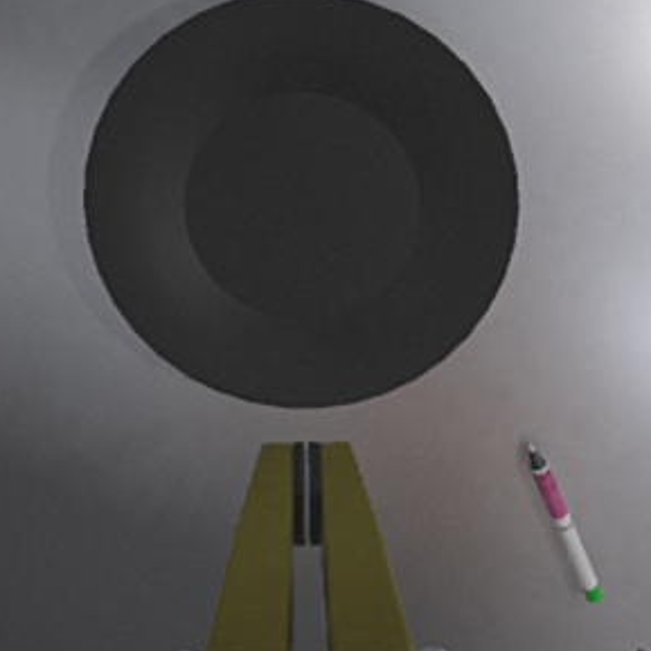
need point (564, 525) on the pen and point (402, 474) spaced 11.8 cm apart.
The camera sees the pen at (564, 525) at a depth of 40.7 cm.
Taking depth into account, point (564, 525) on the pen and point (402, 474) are 9.4 cm apart.
